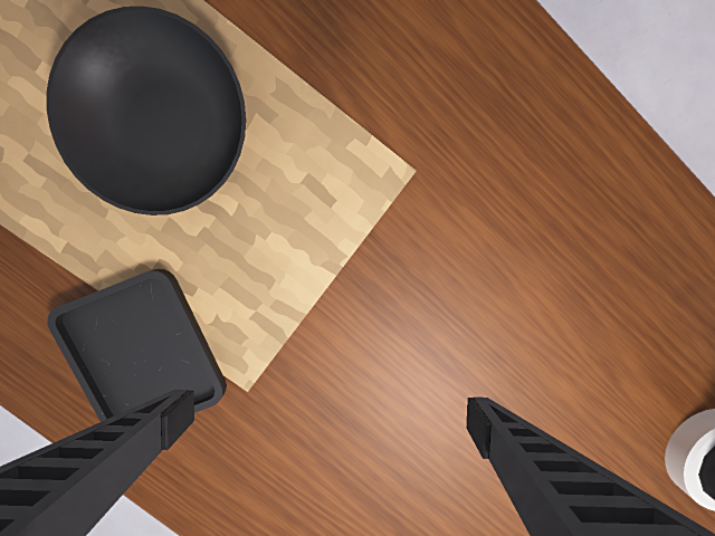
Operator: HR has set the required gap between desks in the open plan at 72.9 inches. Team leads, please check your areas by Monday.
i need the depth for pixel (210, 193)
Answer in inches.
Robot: 10.4 inches
